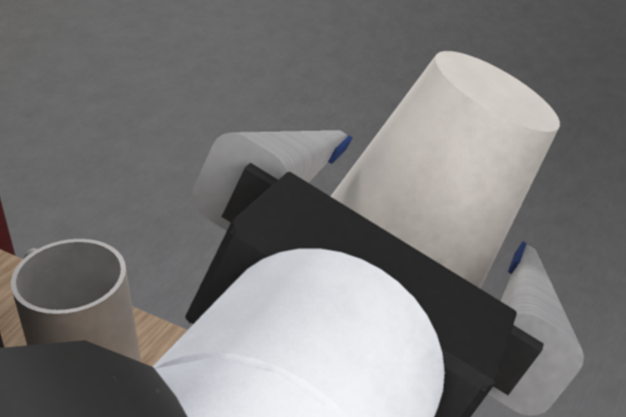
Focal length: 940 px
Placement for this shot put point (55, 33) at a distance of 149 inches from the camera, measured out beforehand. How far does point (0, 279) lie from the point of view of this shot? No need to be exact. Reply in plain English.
Seen from the camera, point (0, 279) lies at a depth of 38 inches.
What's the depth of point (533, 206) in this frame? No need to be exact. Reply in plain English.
Relative to the camera, point (533, 206) sits at a depth of 114 inches.
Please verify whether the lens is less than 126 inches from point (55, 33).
no
